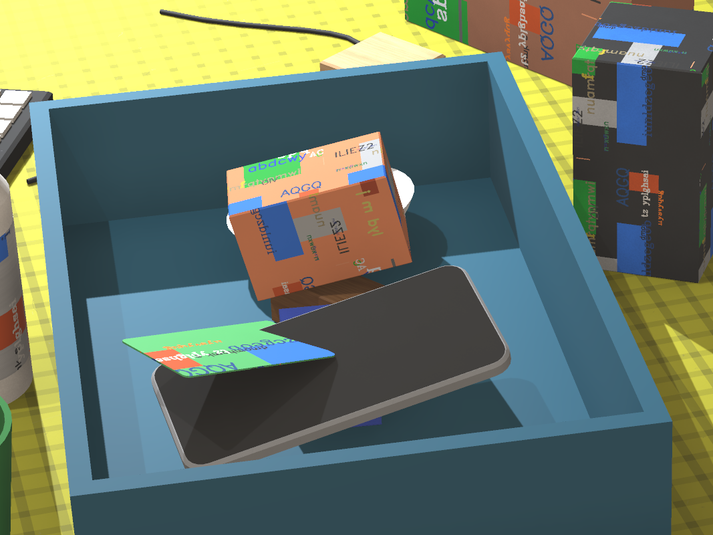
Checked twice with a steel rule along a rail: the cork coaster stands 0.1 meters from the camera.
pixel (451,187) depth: 1.53 meters
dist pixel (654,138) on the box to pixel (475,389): 0.16 meters
